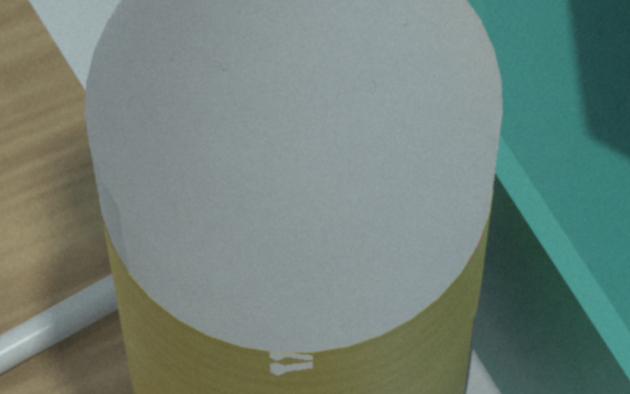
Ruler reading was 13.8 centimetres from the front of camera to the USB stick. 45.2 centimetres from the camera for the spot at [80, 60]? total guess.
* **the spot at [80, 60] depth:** 53.2 centimetres.
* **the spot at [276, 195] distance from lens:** 34.5 centimetres.
